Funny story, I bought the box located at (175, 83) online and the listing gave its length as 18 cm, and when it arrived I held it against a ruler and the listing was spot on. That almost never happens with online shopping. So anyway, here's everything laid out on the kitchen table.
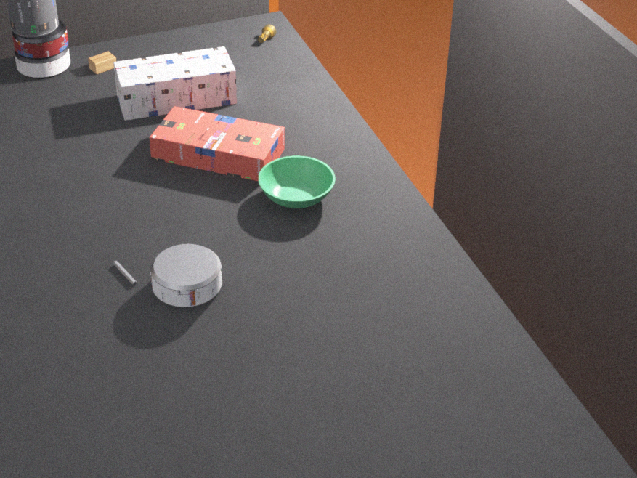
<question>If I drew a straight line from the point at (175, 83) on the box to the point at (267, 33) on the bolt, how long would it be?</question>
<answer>26 cm</answer>
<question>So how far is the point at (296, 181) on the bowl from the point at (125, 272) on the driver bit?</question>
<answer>29 cm</answer>
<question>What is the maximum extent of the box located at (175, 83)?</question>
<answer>18 cm</answer>
